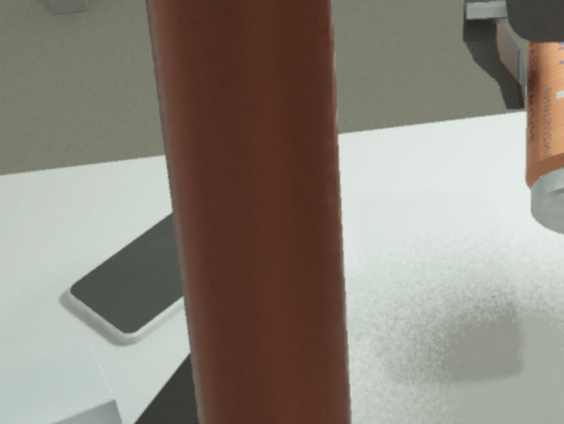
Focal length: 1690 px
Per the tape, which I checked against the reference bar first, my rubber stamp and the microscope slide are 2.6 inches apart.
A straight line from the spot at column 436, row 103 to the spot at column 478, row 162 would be 48.7 inches long.
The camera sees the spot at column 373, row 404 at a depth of 40.2 inches.
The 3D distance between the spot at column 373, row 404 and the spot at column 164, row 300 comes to 6.4 inches.
